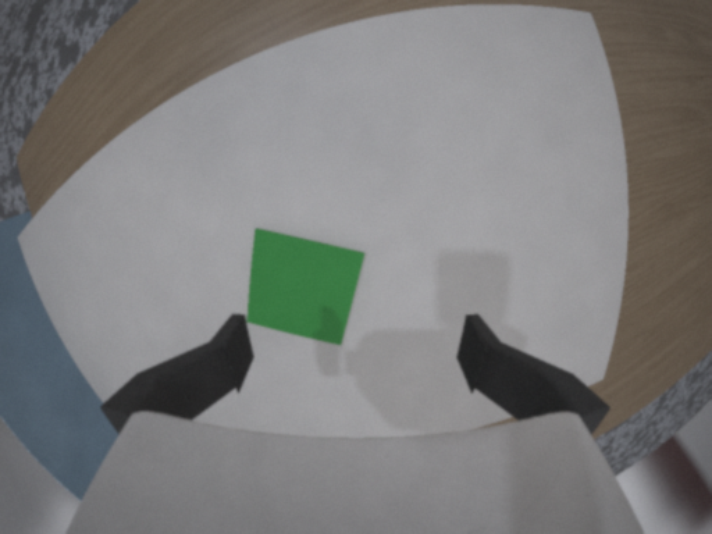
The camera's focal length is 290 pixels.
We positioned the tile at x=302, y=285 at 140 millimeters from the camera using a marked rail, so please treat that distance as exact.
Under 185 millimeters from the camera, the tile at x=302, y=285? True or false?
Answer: true
